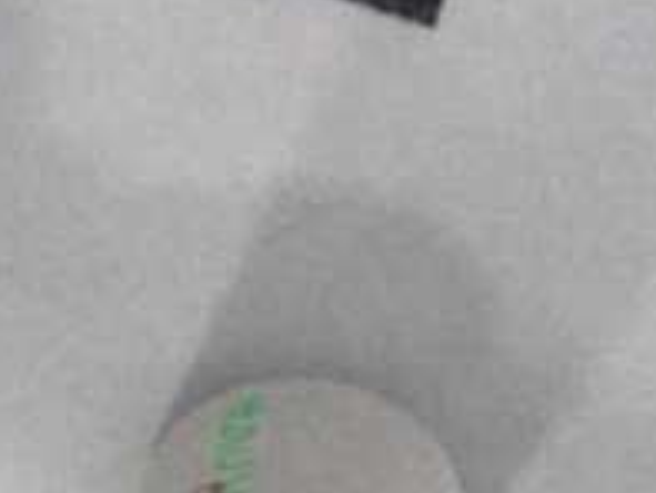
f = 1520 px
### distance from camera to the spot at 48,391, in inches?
11.7

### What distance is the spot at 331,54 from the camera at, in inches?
10.8

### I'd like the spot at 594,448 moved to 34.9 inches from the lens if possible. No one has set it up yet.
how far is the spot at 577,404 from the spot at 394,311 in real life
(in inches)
1.6

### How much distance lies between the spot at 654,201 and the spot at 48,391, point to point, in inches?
4.8

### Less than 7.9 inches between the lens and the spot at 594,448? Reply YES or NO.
NO.

